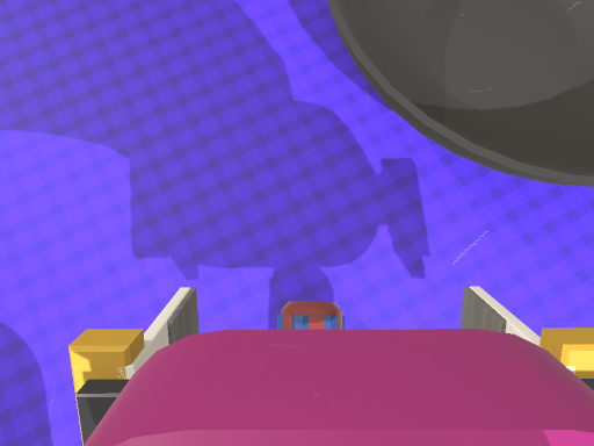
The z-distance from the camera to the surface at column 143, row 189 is 7.2 inches.
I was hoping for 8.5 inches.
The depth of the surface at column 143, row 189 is 7.2 inches.
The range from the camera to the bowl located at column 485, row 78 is 7.5 inches.
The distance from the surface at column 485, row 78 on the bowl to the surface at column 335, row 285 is 4.9 inches.
